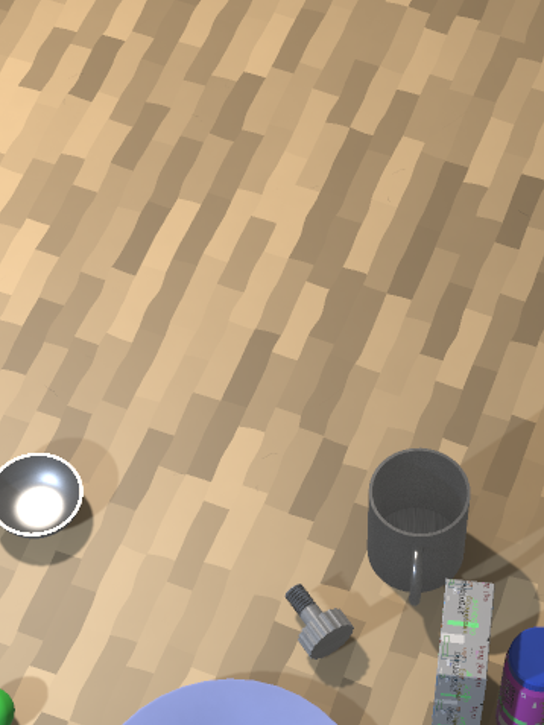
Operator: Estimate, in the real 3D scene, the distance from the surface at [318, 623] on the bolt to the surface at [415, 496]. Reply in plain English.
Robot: Estimated: 0.17 m.
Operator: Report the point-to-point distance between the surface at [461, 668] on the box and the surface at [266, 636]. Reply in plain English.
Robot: Straight line: 0.26 m.
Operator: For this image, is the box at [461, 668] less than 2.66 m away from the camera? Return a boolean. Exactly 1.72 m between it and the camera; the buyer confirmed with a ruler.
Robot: True.
